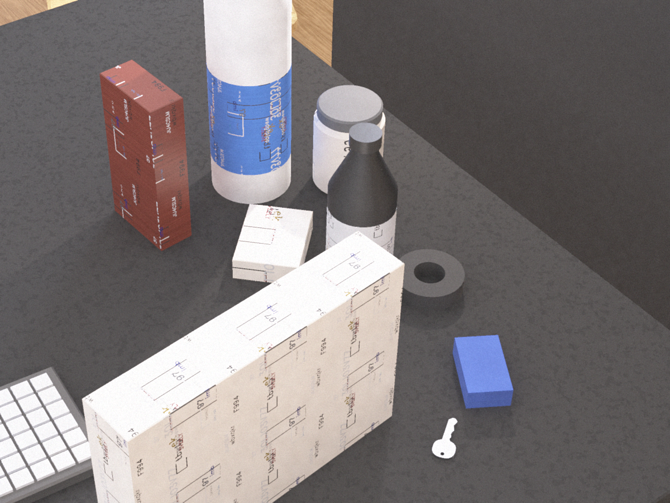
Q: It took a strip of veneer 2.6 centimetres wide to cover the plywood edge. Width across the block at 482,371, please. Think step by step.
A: Distance from the camera ≈ 122.0 cm
Opposite edges: (458, 377), (506, 365)
Apparent size = √((506 − 458)² + (377 − 365)²) = 49 px
Focal length ≈ 1300 px
Real size = distance from the camera × apparent size / focal length = 122.0 × 49 / 1300 = 4.6 cm
